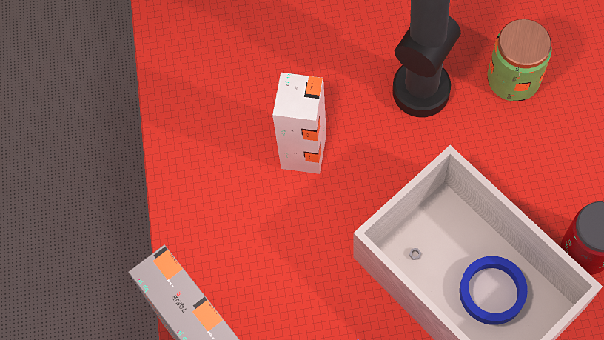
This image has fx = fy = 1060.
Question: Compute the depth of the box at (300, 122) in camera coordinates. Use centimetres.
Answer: About 152 cm

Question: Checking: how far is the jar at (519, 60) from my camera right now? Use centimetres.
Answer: About 164 cm

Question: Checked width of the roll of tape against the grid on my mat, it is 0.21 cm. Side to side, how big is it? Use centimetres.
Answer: About 10 cm, going by the photo. Is 0.21 cm a typo?

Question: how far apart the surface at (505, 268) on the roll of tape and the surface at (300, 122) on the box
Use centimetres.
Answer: About 39 cm

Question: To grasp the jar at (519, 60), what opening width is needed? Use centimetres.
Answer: About 9 cm

